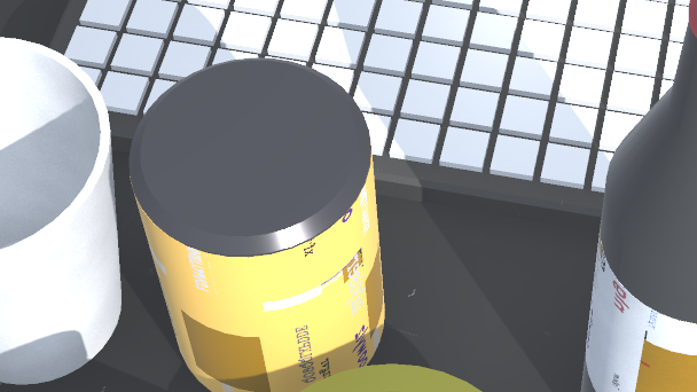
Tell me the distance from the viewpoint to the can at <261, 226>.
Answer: roughly 50.4 cm
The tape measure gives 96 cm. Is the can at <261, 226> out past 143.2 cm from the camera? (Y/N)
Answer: N
